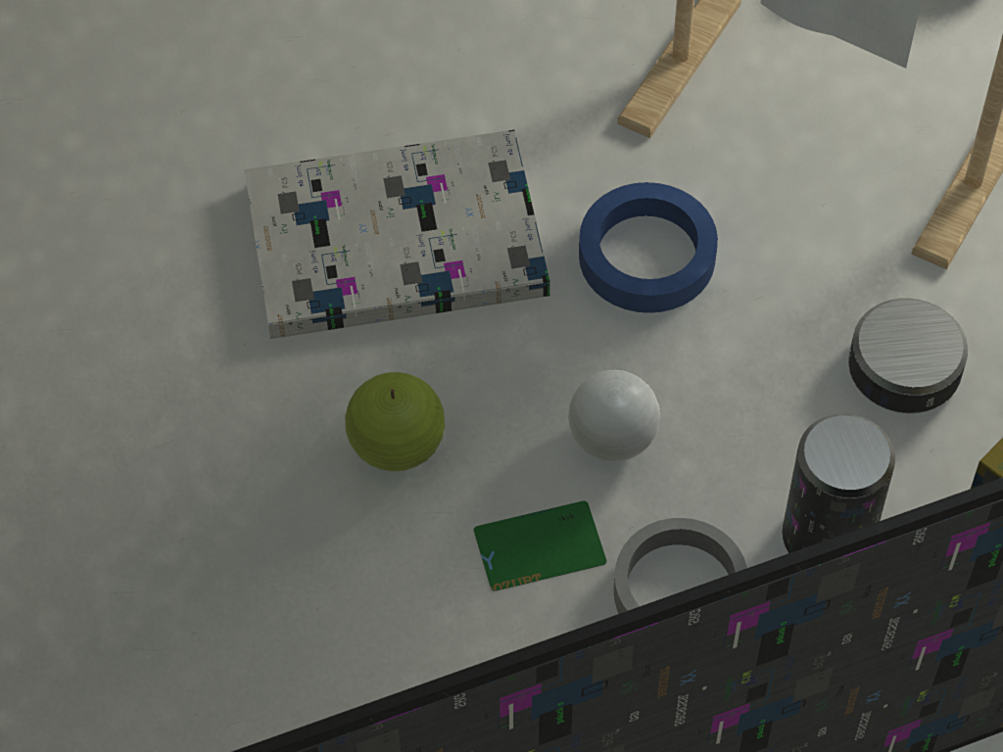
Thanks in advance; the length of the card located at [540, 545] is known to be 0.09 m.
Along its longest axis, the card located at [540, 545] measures 0.09 m.
